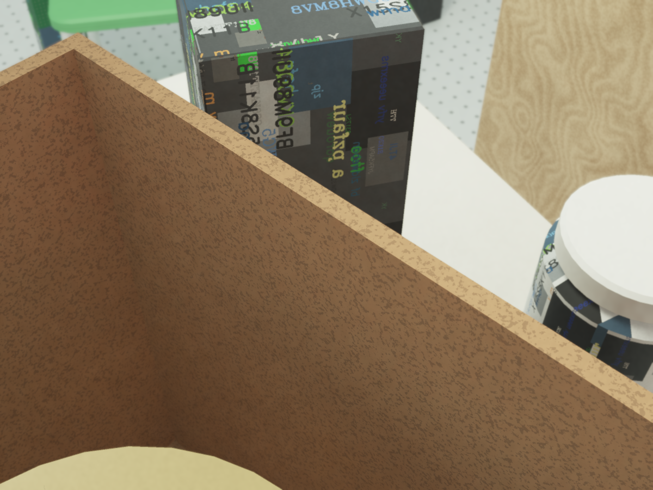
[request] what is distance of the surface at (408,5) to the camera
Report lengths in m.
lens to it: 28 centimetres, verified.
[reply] 0.28 m
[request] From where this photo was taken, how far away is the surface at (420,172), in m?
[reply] 0.55 m
